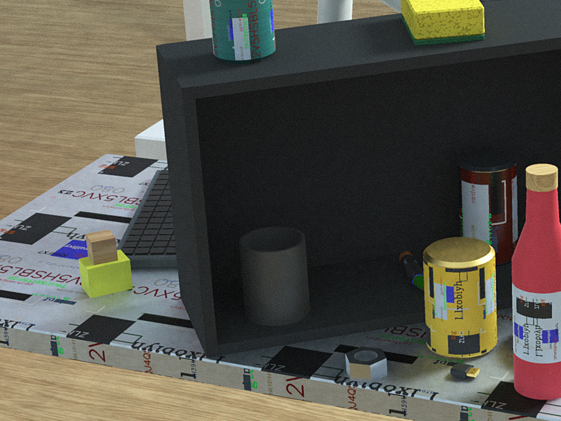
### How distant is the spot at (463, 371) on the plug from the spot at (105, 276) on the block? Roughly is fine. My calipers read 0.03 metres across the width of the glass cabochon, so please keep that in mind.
Around 0.5 metres.

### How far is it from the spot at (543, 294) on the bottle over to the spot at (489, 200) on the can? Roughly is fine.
Around 0.3 metres.

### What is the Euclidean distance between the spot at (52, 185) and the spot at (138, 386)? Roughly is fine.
Around 1.1 metres.

